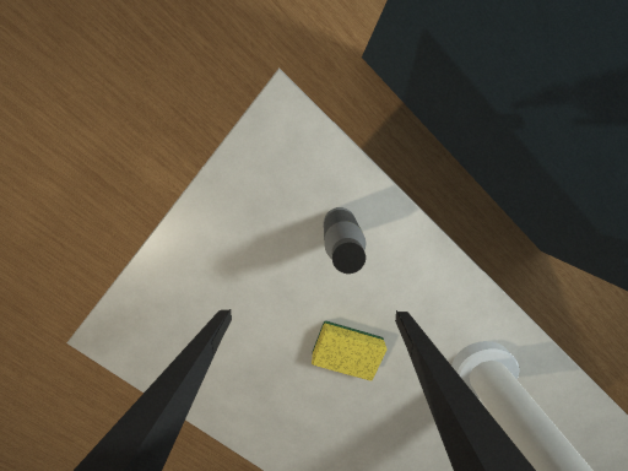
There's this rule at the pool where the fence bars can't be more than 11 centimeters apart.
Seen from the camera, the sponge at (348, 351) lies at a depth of 40 centimeters.
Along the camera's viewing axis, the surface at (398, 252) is 38 centimeters out.
